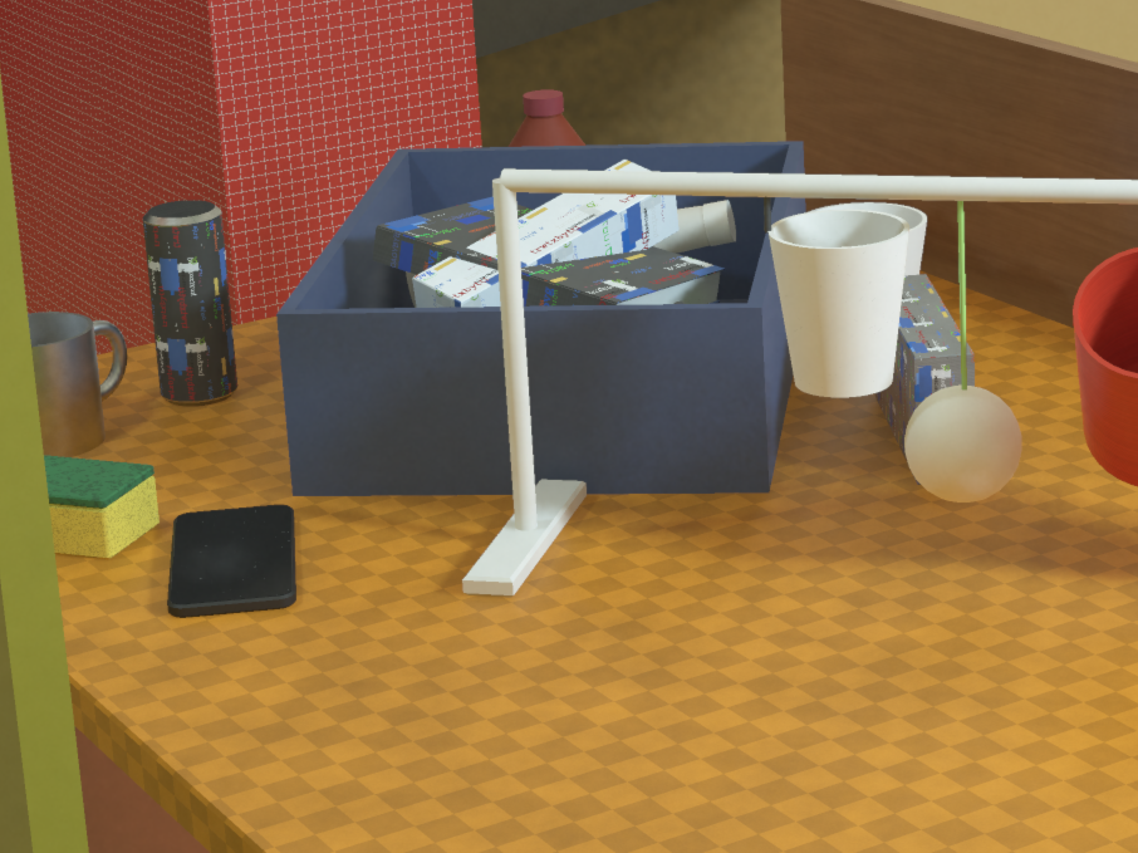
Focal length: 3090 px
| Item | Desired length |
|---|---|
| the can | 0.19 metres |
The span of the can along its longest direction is 0.14 metres.
